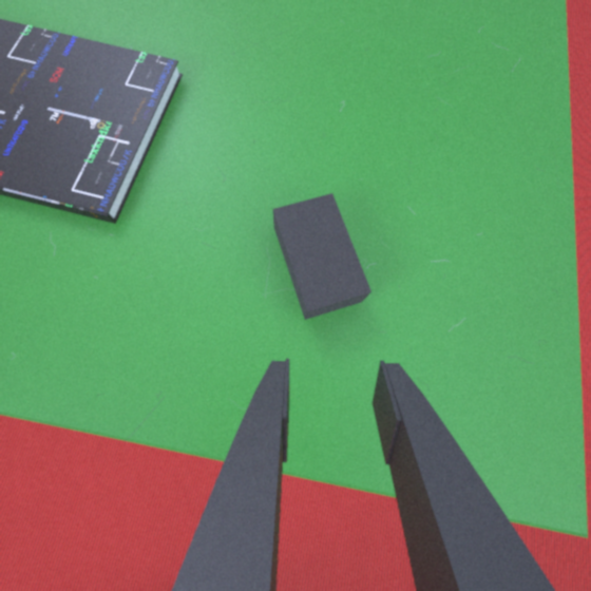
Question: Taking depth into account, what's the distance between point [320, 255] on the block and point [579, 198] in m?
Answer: 1.611 m

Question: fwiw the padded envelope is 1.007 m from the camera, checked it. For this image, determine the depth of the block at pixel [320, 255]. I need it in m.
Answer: 0.177 m

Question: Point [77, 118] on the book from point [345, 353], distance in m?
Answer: 0.222 m

